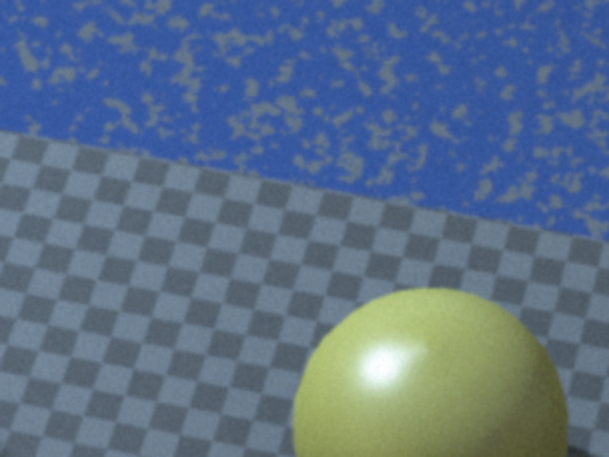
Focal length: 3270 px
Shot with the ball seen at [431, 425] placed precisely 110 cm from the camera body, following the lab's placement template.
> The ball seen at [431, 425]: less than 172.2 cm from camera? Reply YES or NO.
YES
